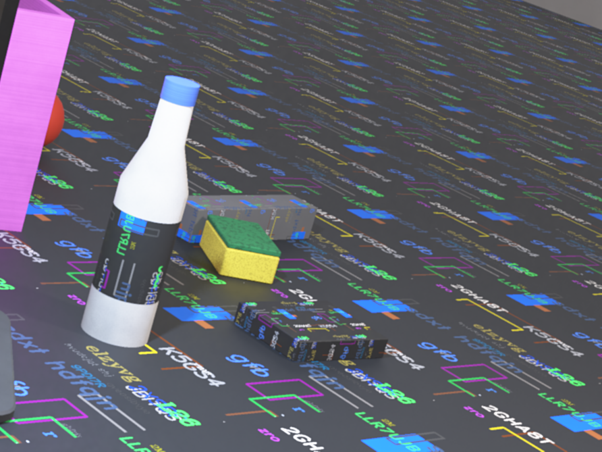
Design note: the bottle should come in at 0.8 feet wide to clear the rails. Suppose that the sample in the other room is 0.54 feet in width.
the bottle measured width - 0.2 feet
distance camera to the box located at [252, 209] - 6 feet
